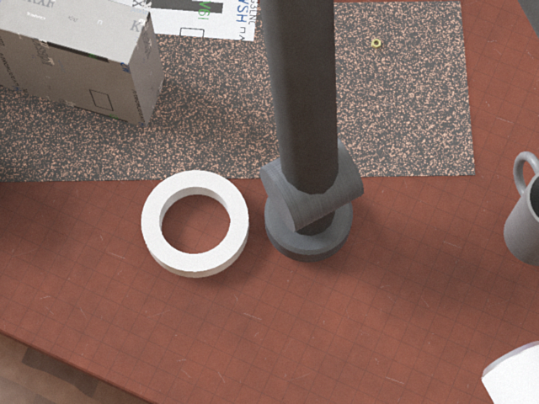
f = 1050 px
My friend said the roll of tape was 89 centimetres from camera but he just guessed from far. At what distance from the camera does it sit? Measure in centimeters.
About 112.7 centimetres.

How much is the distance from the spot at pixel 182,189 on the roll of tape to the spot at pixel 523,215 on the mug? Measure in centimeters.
About 35.6 centimetres.

